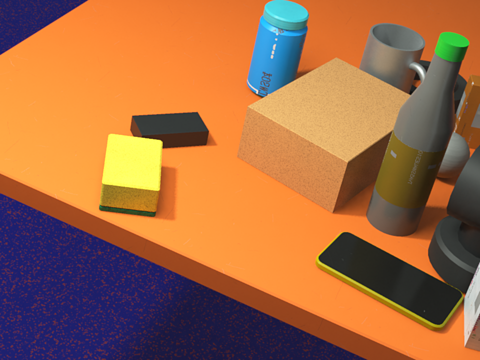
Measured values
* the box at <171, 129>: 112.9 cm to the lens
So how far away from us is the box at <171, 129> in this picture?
112.9 cm
